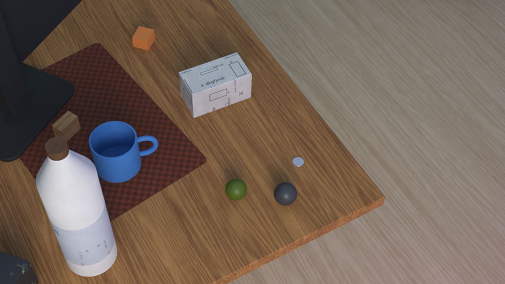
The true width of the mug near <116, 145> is 10.6 centimetres.
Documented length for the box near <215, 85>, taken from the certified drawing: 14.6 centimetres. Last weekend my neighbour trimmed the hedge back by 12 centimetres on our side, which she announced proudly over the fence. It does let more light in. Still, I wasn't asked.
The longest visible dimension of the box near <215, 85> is 14.6 centimetres.
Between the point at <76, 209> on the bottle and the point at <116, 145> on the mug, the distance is 34 centimetres.
